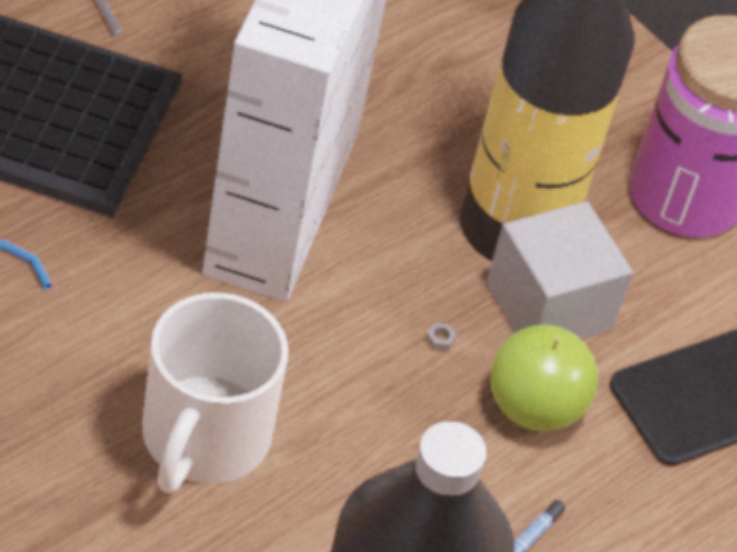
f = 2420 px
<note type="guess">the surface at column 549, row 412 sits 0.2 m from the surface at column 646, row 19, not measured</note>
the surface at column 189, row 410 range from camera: 1.4 m
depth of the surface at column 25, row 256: 1.5 m
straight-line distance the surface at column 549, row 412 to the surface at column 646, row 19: 0.7 m
